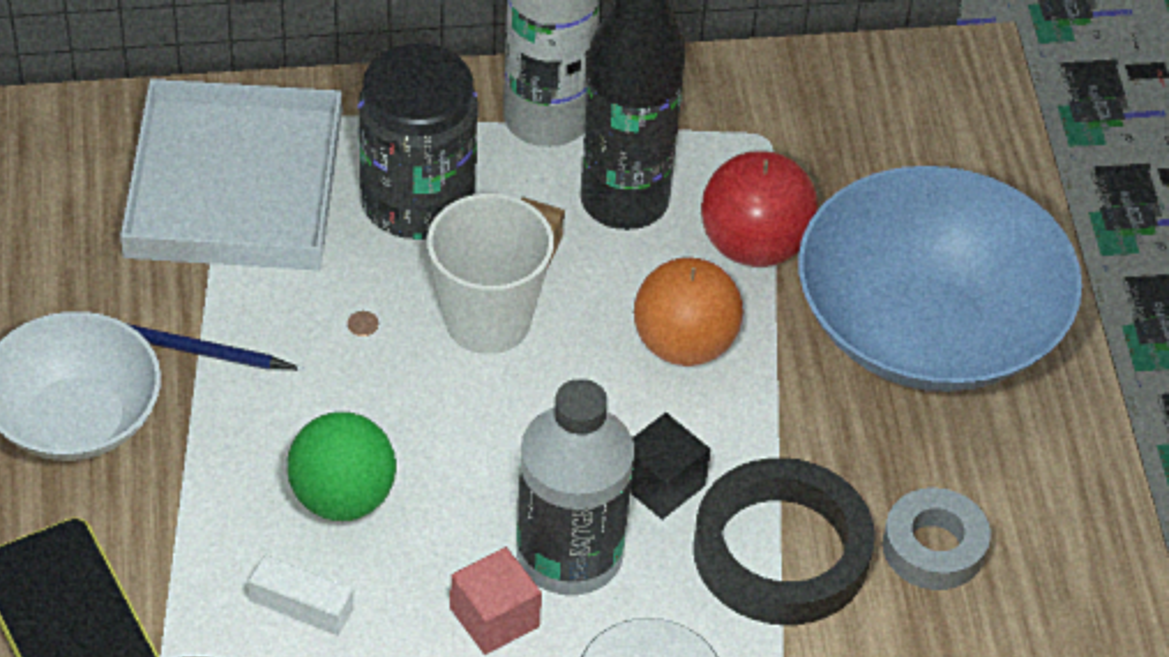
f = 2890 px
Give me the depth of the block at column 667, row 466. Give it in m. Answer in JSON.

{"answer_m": 1.74}

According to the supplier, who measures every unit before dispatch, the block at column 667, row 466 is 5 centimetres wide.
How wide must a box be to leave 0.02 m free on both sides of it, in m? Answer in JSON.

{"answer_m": 0.09}

